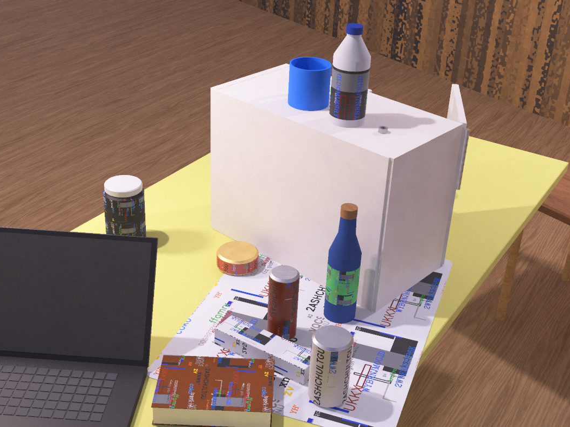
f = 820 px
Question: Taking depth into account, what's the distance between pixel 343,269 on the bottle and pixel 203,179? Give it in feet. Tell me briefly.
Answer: The Euclidean distance from pixel 343,269 on the bottle to pixel 203,179 measures 2.2 feet.

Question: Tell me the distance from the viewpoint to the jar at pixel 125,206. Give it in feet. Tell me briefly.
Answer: The jar at pixel 125,206 is at a depth of 5.4 feet.

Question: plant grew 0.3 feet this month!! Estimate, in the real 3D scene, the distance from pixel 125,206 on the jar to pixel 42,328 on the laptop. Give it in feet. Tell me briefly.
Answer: Straight-line distance, pixel 125,206 on the jar to pixel 42,328 on the laptop: 1.2 feet.

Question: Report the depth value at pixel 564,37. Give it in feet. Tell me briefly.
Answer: The range from the camera to pixel 564,37 is 13.1 feet.

